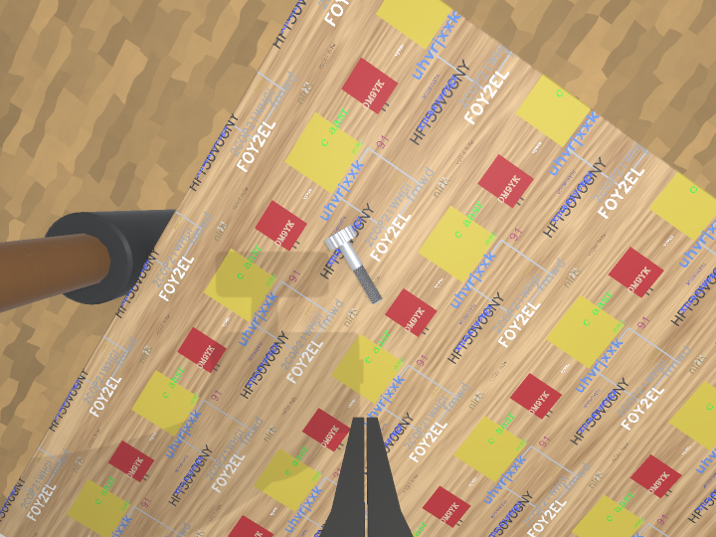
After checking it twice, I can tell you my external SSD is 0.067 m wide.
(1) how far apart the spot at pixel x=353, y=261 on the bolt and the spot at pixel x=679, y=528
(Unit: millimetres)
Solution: 446 mm
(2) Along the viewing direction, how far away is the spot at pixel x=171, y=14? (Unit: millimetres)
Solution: 1248 mm
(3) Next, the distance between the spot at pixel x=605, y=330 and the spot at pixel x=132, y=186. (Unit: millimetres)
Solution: 1386 mm
